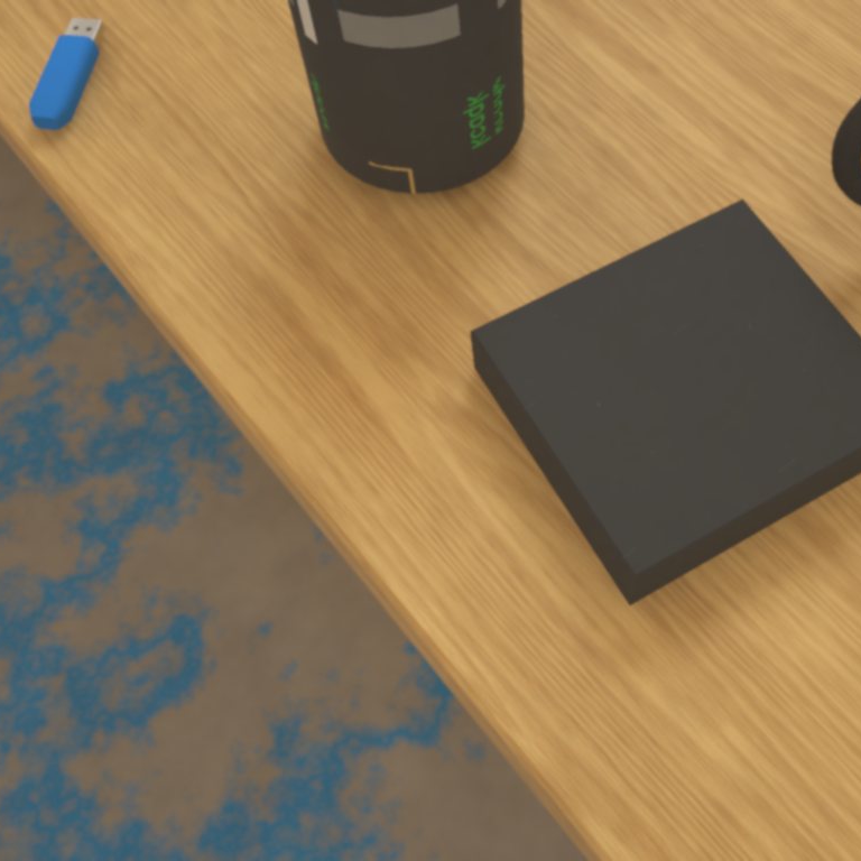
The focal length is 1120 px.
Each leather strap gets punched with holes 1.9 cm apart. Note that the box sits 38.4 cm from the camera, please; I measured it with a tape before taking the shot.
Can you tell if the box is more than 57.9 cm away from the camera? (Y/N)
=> N
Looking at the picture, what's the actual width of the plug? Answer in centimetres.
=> 1.8 cm
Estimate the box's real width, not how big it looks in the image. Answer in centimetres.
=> 12 cm
